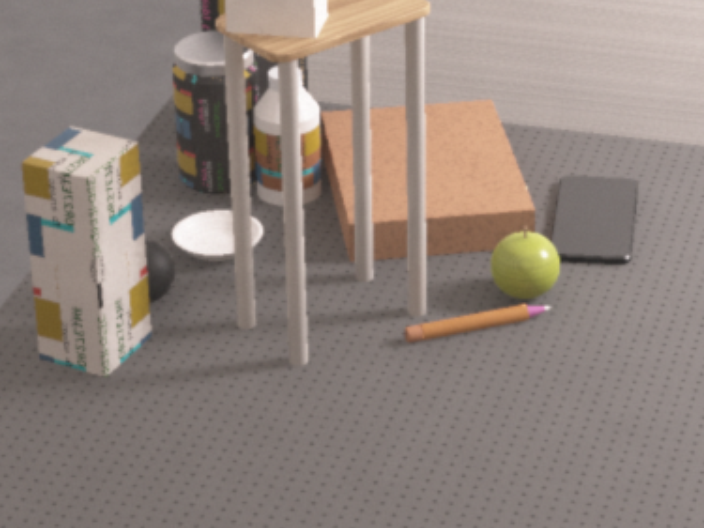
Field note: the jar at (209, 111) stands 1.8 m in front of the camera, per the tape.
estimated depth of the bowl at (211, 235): 1.78 m
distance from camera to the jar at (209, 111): 1.8 m
